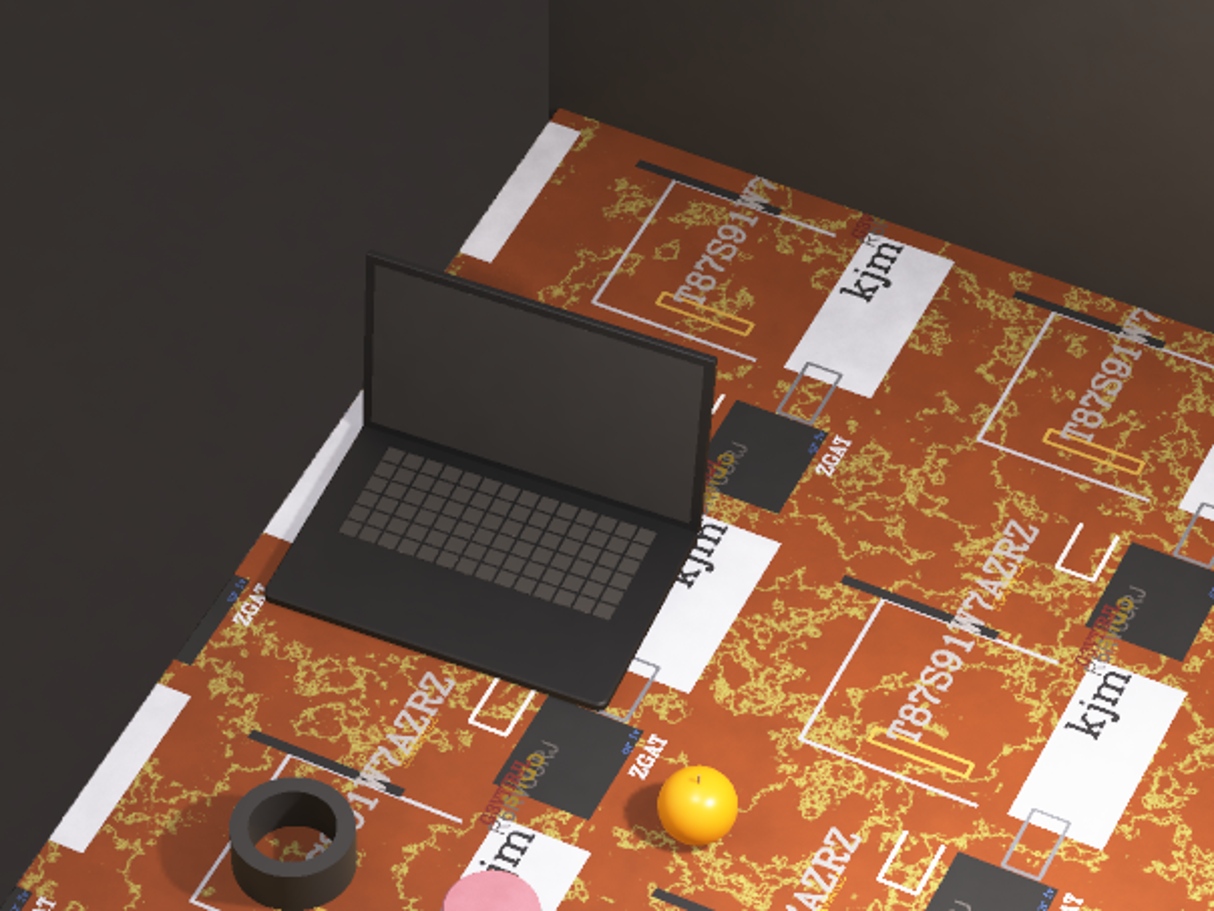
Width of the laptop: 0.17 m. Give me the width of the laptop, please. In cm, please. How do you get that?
Real span = 17.0 cm (given)
So the width is 17.0 cm.
